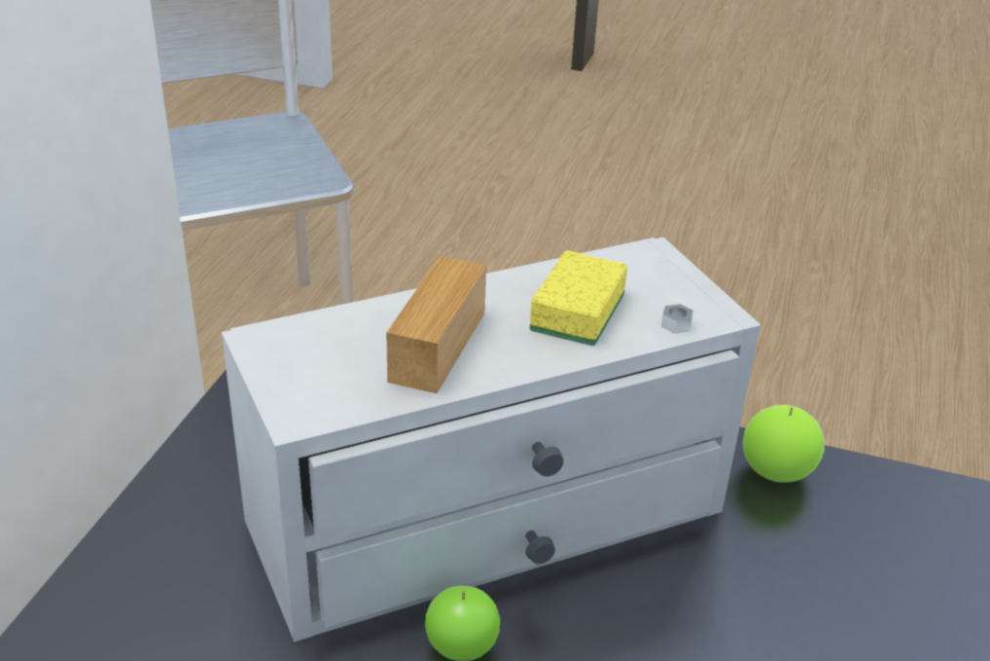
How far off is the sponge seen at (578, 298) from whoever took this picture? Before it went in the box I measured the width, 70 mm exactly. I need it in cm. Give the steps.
Real size ≈ 7.0 cm (your figure)
Edges: (540, 287), (617, 307)
Size in pixels = sqrt((617 - 540)^2 + (307 - 287)^2) = 80 px
Focal length ≈ 1190 px
Distance = focal length * real size / size in pixels = 1190 * 7.0 / 80 = 104.1 cm
